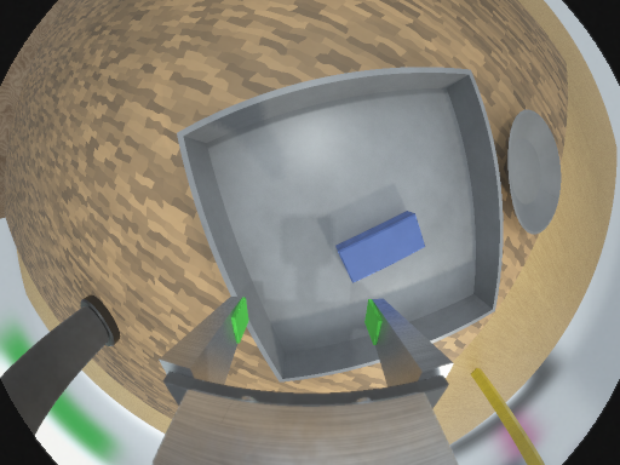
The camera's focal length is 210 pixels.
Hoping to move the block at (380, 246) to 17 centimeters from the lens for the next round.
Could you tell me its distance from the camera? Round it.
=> Roughly 15 centimeters
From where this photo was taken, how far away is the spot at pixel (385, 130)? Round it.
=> Roughly 15 centimeters
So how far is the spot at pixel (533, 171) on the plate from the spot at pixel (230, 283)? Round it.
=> Roughly 35 centimeters
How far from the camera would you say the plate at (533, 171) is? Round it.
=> Roughly 15 centimeters
